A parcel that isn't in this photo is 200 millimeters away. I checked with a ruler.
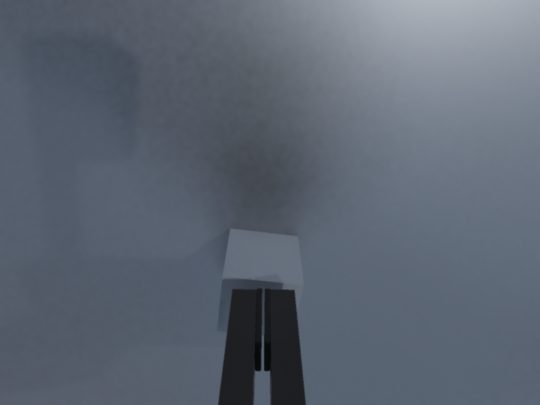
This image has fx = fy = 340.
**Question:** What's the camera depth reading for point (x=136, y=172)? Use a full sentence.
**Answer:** The range from the camera to point (x=136, y=172) is 148 millimeters.

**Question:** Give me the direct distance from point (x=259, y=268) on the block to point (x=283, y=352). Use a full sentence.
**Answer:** Measured point to point, point (x=259, y=268) on the block and point (x=283, y=352) are 43 millimeters apart.

